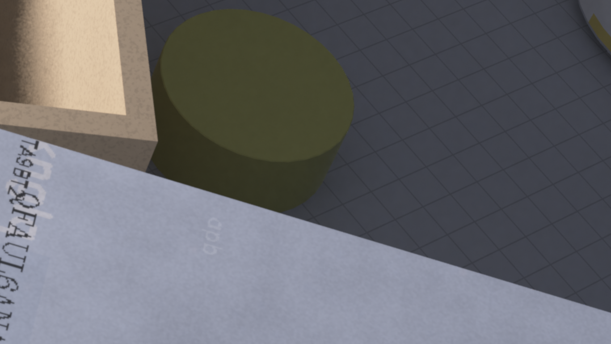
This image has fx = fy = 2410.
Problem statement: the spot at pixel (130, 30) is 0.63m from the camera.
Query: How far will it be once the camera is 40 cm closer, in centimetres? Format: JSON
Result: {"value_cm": 23}
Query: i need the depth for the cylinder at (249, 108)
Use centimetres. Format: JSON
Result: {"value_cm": 77.4}
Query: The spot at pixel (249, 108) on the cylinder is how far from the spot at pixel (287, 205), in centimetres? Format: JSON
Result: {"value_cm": 3.6}
